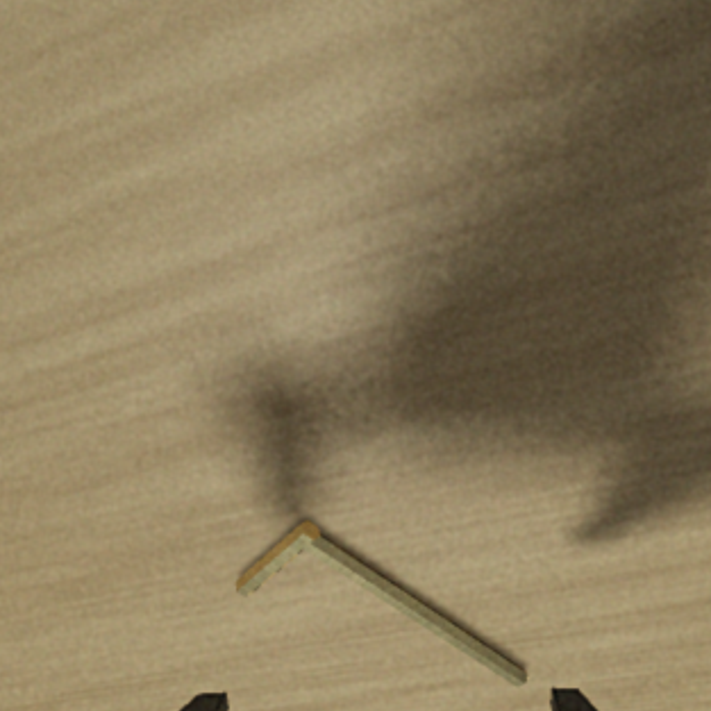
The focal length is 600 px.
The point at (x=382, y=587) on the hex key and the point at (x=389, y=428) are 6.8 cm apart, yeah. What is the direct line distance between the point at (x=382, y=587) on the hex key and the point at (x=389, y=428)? It comes to 6.8 cm.
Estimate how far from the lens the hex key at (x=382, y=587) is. Depth: 21.3 cm.
